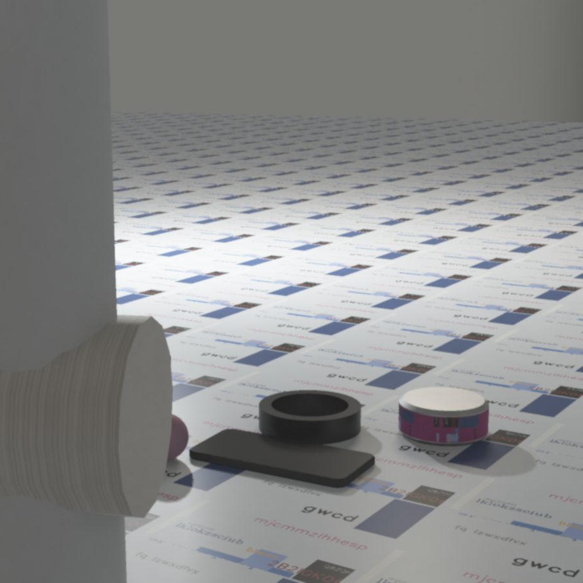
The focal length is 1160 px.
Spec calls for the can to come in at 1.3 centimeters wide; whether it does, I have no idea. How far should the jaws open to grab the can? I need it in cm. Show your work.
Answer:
Distance from the camera ≈ 110.1 cm
Edge pixels: (398, 416), (488, 416)
Span in the image = 488 - 398 = 90 px
Physical span = distance from the camera * span in the image / focal length = 110.1 * 90 / 1160 = 8.5 cm
